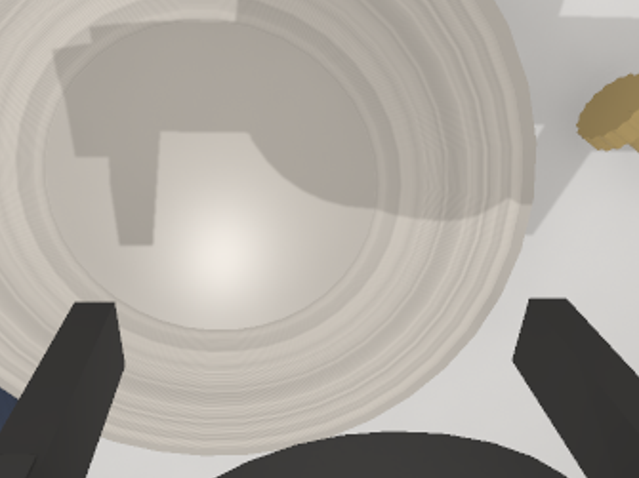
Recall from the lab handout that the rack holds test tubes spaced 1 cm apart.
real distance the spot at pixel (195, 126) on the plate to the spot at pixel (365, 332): 7.9 cm.
